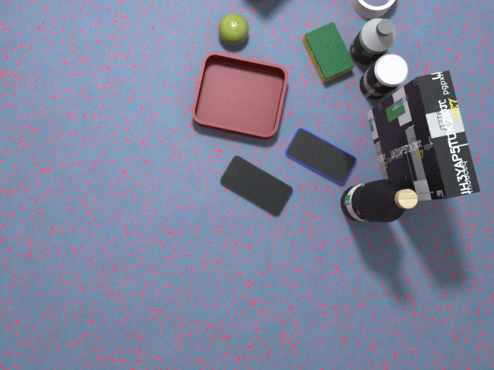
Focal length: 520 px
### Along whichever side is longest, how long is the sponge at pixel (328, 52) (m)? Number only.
0.11

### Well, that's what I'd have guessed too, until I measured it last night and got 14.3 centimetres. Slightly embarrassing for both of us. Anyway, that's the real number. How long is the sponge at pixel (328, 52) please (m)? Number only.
0.143

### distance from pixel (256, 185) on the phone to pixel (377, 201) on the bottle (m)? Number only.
0.374

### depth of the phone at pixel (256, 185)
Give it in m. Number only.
1.432

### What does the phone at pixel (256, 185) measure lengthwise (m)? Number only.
0.187

